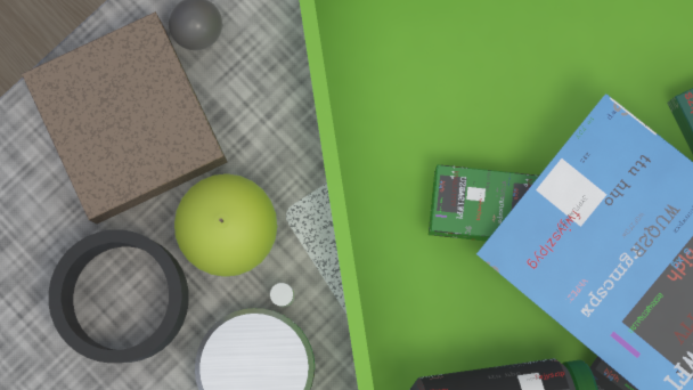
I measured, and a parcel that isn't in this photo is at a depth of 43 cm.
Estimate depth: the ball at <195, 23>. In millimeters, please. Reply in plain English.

Relative to the camera, the ball at <195, 23> sits at a depth of 1119 mm.

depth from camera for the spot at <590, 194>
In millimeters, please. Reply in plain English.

Relative to the camera, the spot at <590, 194> sits at a depth of 1064 mm.

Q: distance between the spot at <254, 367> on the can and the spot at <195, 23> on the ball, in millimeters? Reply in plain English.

Going straight from the spot at <254, 367> on the can to the spot at <195, 23> on the ball covers 253 mm.

